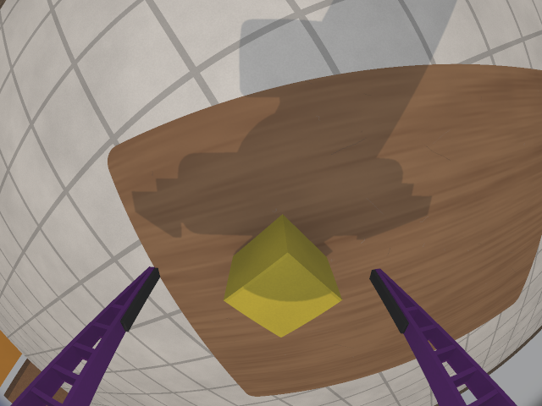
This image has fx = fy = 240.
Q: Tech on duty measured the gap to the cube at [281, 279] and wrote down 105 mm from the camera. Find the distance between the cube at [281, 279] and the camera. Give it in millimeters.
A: 105
